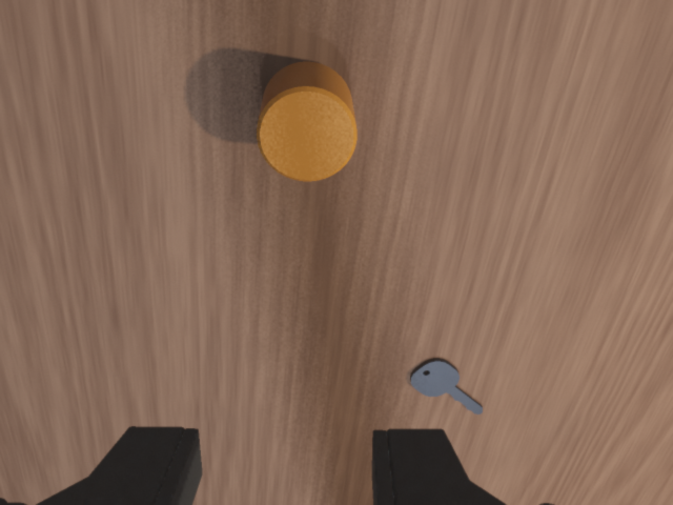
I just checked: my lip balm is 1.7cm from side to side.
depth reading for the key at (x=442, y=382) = 34cm
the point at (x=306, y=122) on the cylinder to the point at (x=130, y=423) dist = 23cm
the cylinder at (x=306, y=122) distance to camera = 22cm
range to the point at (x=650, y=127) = 26cm
